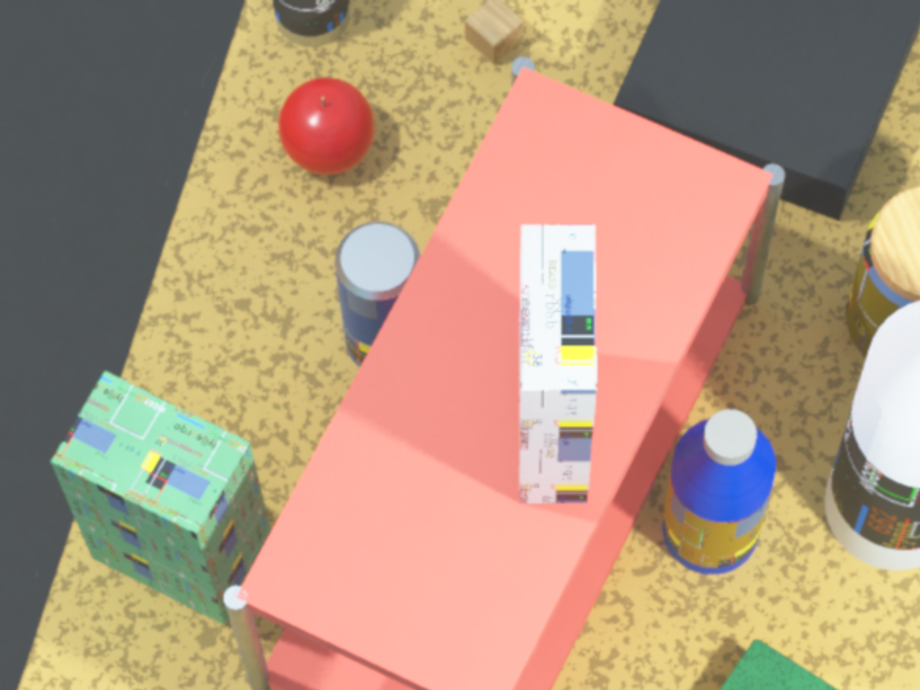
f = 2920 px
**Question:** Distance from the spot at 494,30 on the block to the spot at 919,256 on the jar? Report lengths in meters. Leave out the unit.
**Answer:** 0.35

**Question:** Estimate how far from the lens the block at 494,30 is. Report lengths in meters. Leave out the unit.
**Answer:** 1.97

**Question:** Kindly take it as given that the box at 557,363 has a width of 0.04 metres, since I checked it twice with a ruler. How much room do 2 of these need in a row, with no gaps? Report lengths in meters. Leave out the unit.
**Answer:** 0.08

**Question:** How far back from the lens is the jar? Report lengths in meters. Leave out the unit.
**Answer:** 1.83

